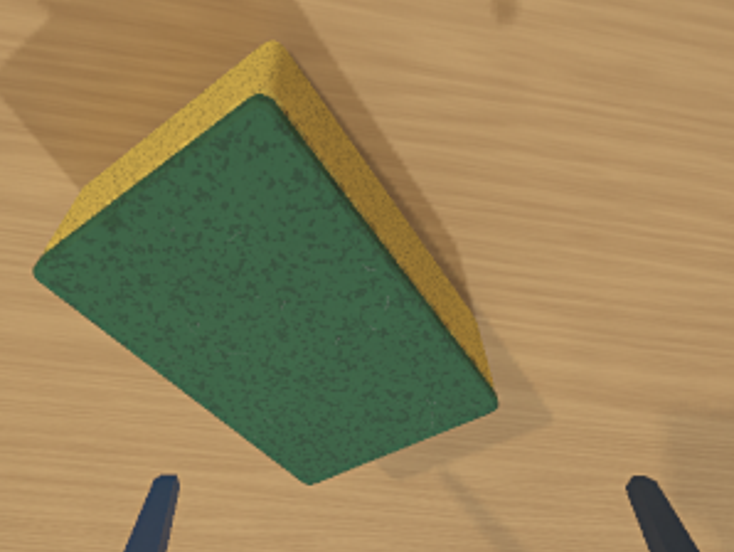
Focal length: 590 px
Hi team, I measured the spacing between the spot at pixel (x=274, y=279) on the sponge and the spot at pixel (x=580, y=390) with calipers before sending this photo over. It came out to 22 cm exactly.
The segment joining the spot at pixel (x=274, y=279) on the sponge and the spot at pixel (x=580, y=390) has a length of 22 cm.
